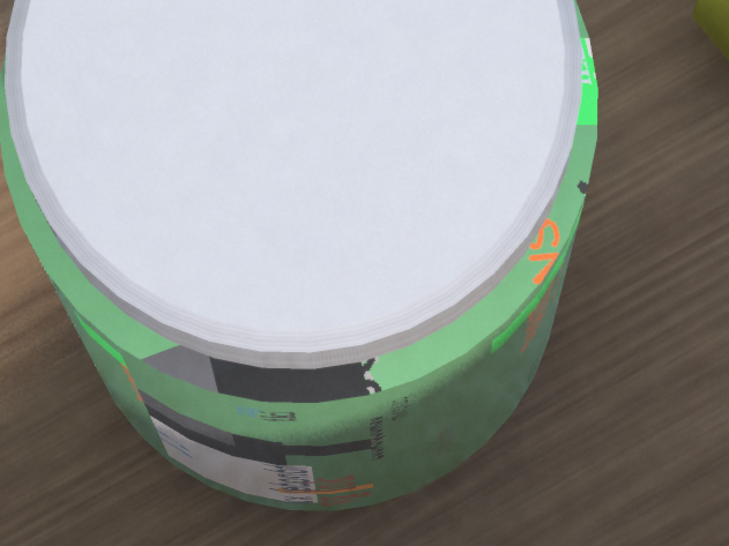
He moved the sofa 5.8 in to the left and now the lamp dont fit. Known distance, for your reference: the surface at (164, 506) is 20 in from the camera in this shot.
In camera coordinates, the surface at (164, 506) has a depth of 20 in.
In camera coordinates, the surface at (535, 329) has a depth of 17.5 in.
